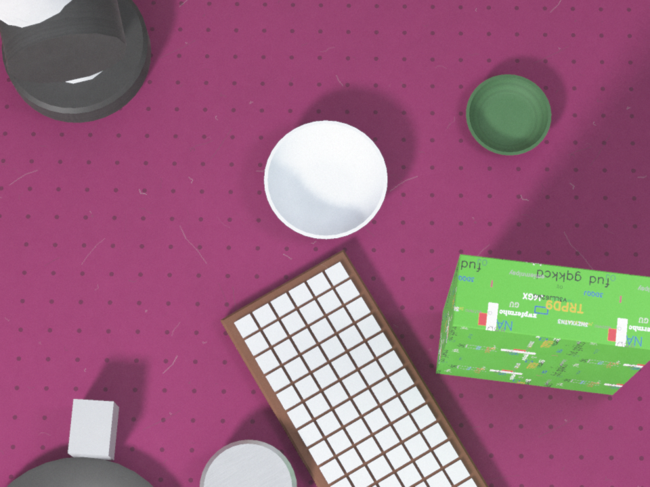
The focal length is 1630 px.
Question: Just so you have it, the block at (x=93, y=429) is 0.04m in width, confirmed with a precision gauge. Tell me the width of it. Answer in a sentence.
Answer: It's 0.04m, as stated.

